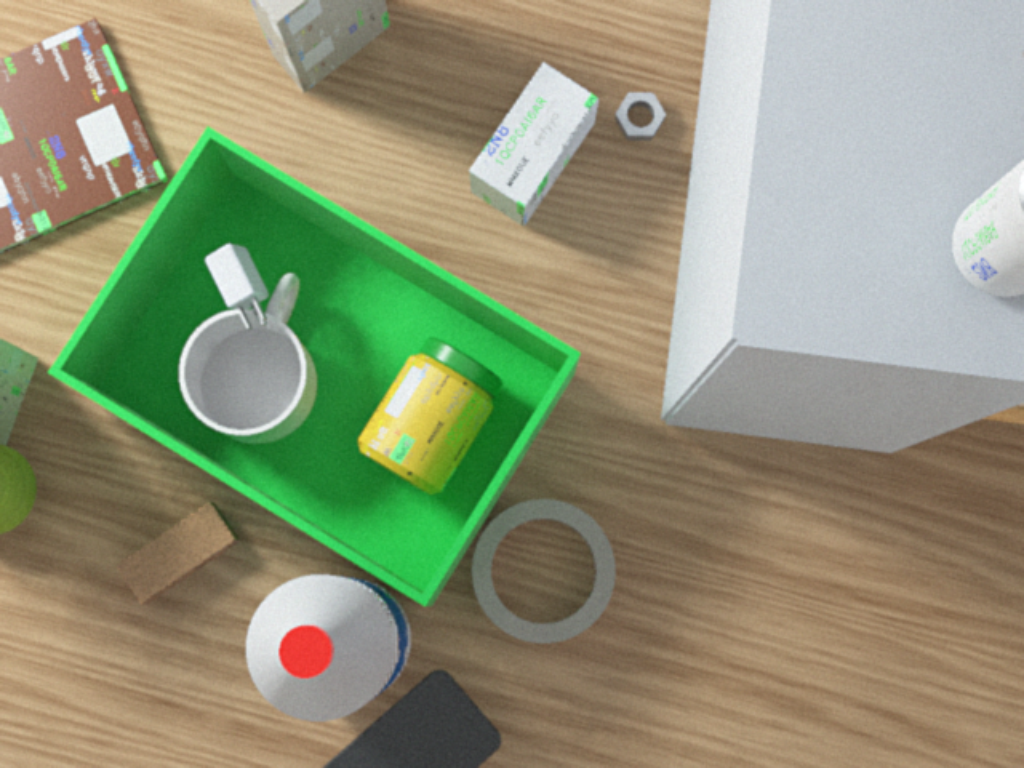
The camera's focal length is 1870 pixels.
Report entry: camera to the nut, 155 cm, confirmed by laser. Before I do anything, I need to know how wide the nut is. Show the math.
Distance from the camera = 155.0 cm (as stated)
Edge pixels: (616, 116), (664, 116)
Size in pixels = 664 - 616 = 48 px
Actual size = distance from the camera * size in pixels / focal length = 155.0 * 48 / 1870 = 4.0 cm
